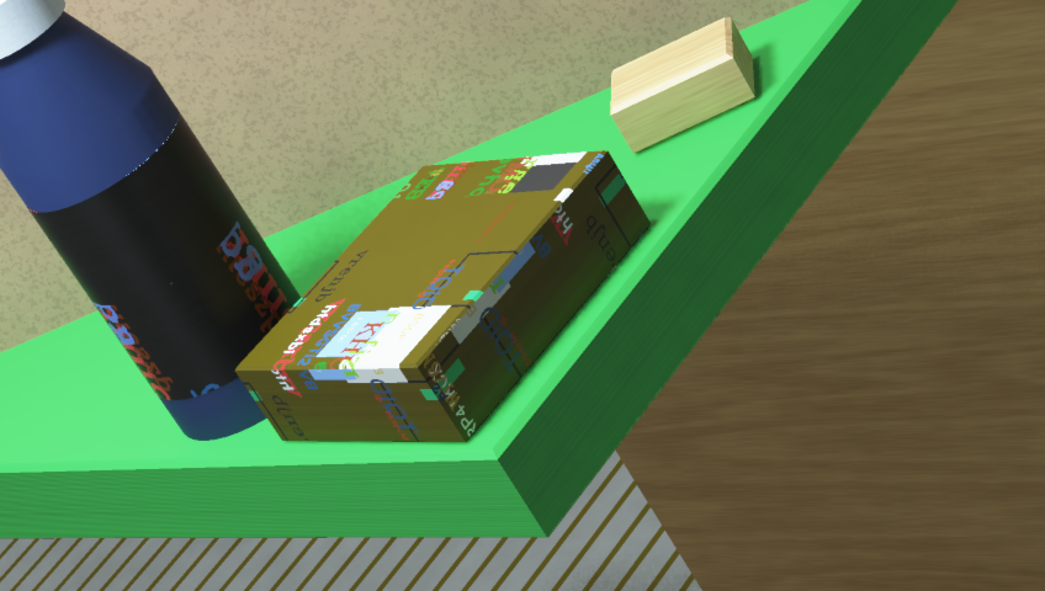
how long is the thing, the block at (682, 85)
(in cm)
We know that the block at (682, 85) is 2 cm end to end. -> 2
